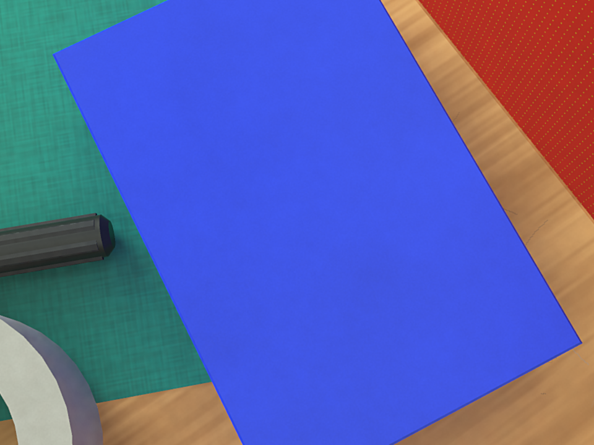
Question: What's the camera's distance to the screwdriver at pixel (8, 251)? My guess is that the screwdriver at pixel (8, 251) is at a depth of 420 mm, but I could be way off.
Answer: 332 mm

